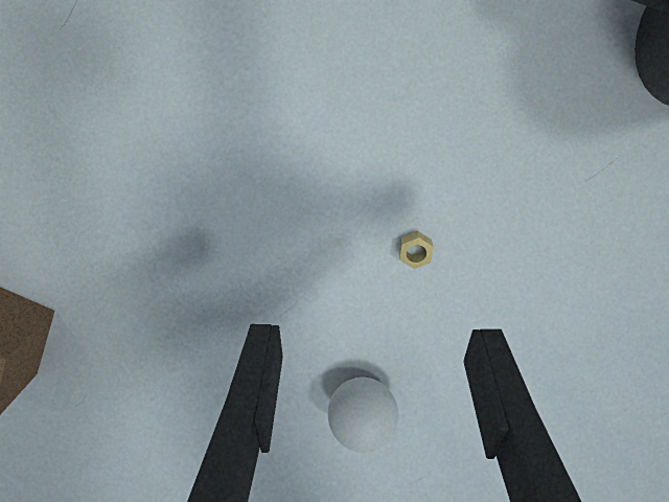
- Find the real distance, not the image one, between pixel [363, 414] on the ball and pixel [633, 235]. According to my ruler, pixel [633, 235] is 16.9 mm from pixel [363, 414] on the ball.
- It looks closer to 16.9 cm, so I'd double-check that 16.9 mm.
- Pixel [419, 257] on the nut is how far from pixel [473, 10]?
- 11.5 cm
